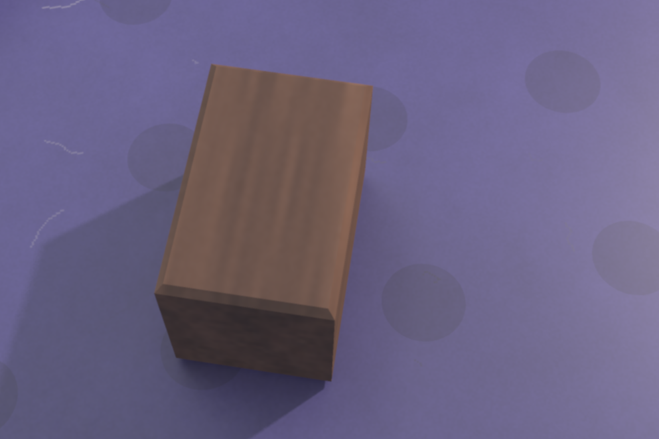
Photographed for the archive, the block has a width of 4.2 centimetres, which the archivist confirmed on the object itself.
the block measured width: 4.2 centimetres
